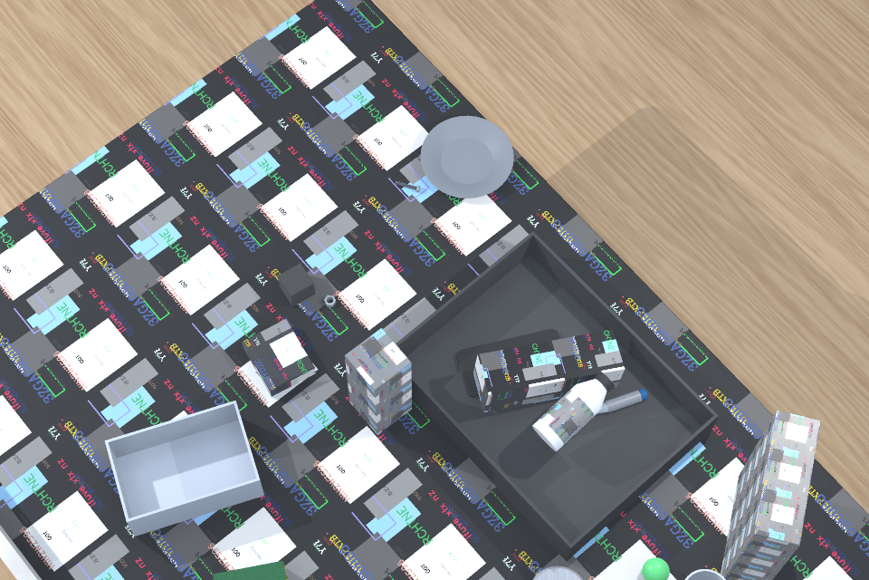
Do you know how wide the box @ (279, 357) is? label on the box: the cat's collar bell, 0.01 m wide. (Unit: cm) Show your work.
Depth ≈ 255.7 cm
Edges: (256, 370), (301, 344)
Apparent span = √((301 - 256)² + (370 - 344)²) = 52 px
Focal length ≈ 1690 px
Physical span = depth · apparent span / focal length = 255.7 · 52 / 1690 = 7.9 cm
